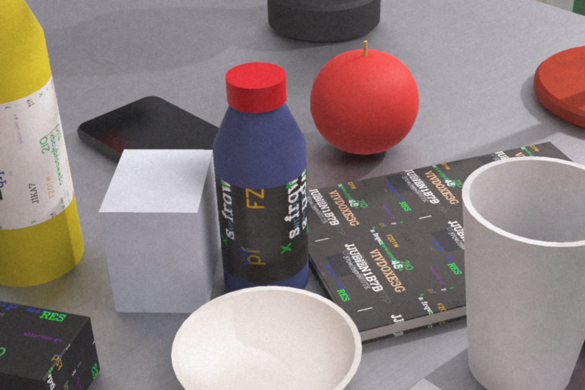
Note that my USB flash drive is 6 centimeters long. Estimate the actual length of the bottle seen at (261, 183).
~12 centimeters
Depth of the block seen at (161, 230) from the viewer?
~45.7 centimeters
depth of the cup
~37.7 centimeters
